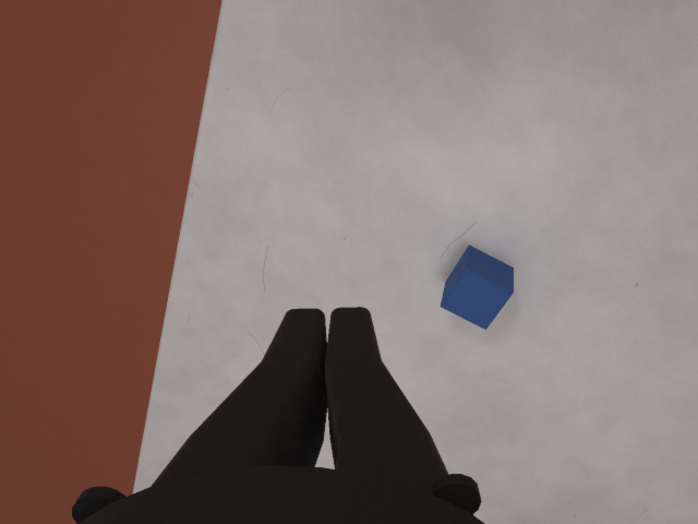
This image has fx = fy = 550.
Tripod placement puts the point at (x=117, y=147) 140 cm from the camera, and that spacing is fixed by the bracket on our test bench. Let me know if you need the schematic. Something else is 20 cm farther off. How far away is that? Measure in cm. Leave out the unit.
160
